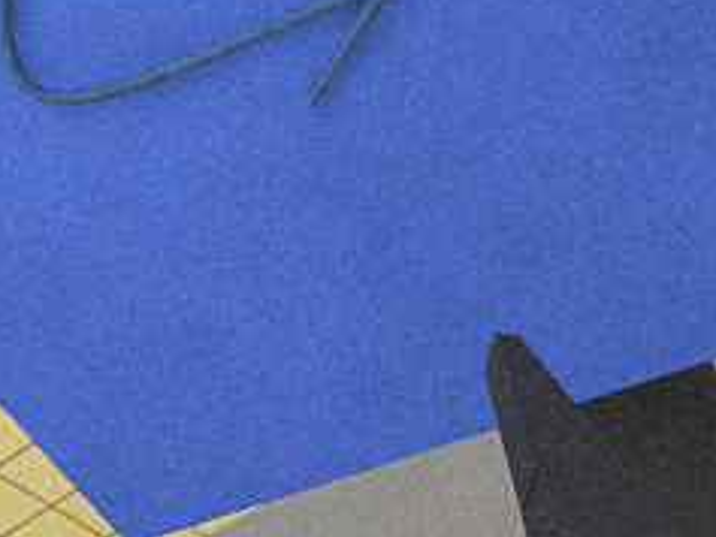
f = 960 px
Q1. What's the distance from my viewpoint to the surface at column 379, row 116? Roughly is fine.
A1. 12 inches.

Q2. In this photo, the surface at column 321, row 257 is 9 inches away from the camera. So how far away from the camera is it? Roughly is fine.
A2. That's 9 inches.

